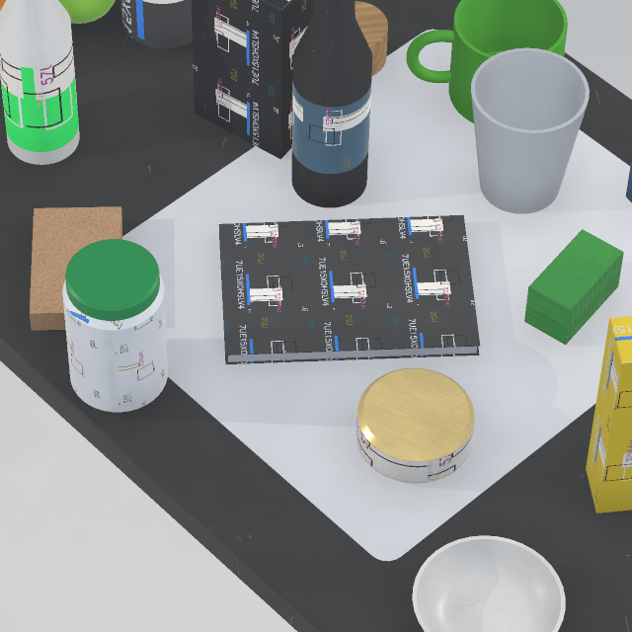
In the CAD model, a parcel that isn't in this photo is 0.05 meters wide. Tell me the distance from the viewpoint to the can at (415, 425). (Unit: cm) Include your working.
True size ≈ 8.4 cm
Edges: (356, 425), (473, 425)
Size in pixels = 473 - 356 = 117 px
Focal length ≈ 2700 px
Depth = focal length * true size / size in pixels = 2700 * 8.4 / 117 = 193.8 cm
